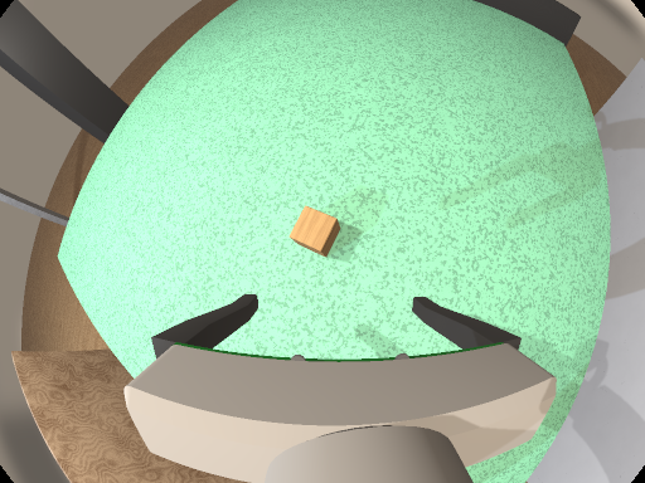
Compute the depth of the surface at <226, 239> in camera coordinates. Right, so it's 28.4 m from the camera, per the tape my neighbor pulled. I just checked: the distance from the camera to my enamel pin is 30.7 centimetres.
It looks closer to 28.4 centimetres, so I'd double-check that 28.4 m.
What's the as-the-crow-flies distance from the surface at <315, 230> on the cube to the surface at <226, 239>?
12.5 centimetres
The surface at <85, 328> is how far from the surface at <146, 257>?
198.6 centimetres
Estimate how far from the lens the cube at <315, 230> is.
23 centimetres
